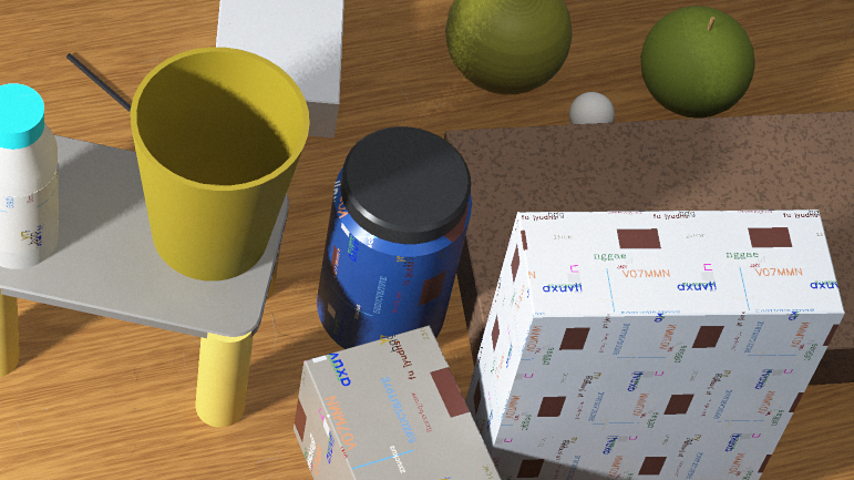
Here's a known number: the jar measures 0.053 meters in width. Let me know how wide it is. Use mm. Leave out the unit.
53
